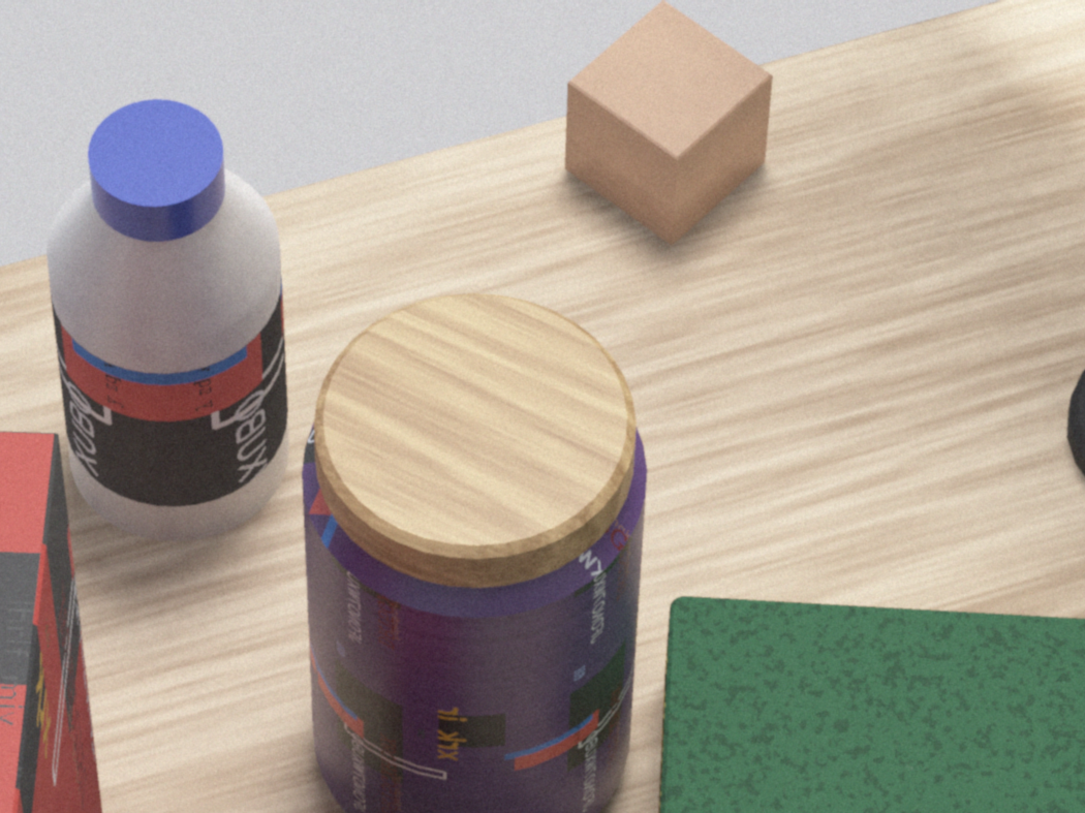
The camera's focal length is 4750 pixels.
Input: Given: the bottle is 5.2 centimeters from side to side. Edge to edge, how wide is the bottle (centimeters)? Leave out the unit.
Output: 5.2
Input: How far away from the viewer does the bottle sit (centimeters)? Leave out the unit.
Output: 106.3
